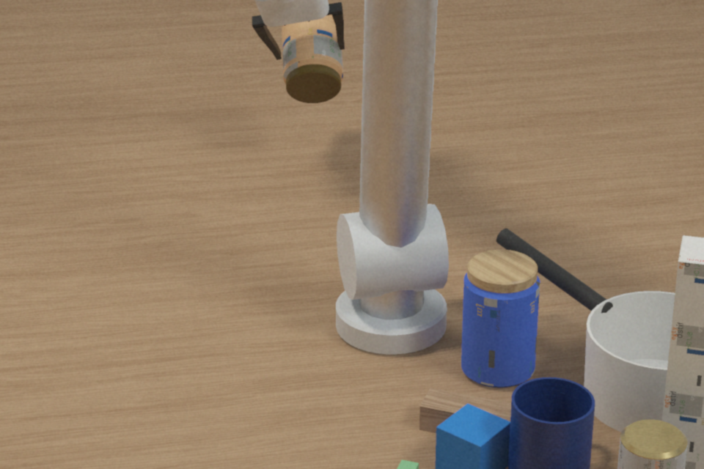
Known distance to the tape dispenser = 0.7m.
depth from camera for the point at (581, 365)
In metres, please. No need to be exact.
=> 2m
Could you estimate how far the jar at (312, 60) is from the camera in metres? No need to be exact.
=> 2.3m
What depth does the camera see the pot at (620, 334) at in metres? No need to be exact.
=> 2m
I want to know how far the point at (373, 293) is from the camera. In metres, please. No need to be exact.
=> 2m
